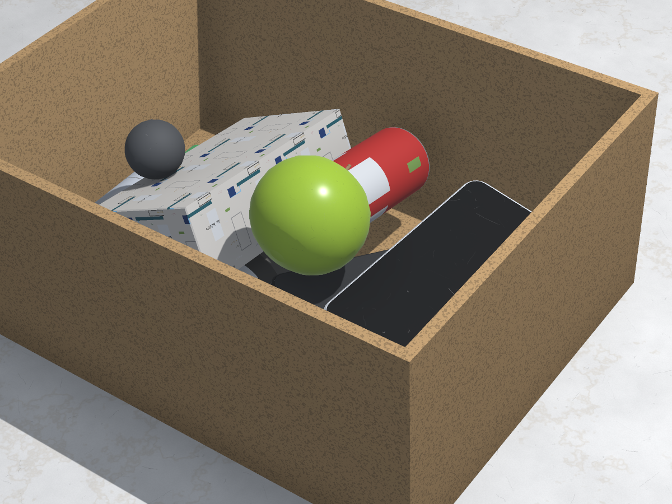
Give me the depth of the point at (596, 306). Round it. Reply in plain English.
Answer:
The distance between the lens and the point at (596, 306) is 103 centimetres.
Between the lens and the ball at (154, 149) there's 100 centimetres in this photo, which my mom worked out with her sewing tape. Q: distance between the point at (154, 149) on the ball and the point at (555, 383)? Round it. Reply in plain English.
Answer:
The direct distance between the point at (154, 149) on the ball and the point at (555, 383) works out to 31 centimetres.
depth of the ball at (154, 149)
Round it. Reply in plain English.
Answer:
The ball at (154, 149) is at a depth of 100 centimetres.
